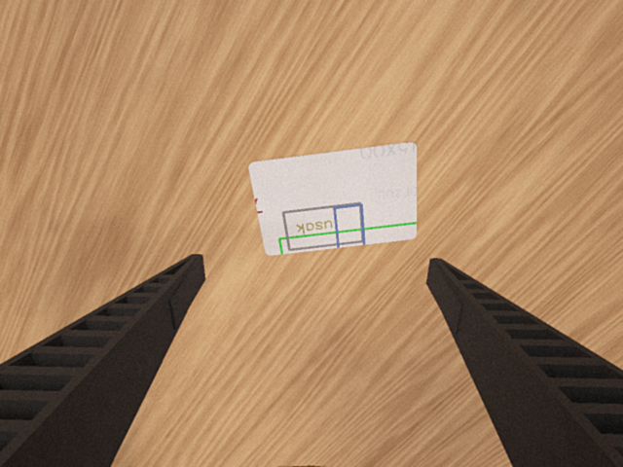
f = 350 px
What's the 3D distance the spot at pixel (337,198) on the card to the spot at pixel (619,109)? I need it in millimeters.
about 144 mm
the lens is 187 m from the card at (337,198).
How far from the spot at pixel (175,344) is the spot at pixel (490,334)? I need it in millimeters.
about 198 mm
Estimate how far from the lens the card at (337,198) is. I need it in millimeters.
Roughly 187 mm. The 187 m figure must have the wrong number or unit.
